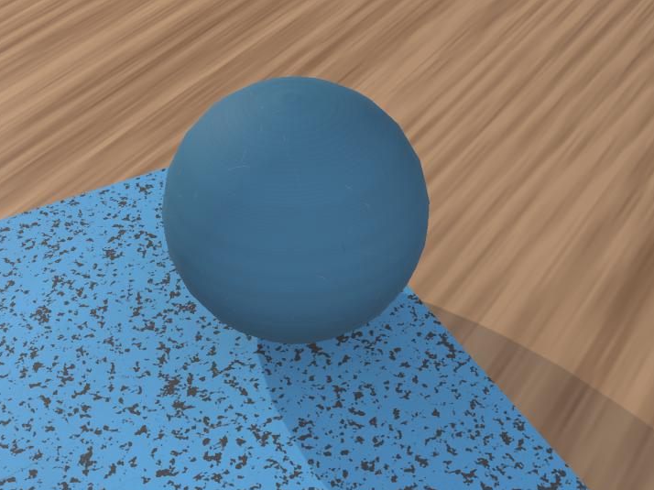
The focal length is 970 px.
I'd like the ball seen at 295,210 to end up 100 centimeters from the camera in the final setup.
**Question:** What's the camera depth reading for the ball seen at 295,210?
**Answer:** 18 centimeters

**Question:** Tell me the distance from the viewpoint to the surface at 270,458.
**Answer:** 19.5 centimeters

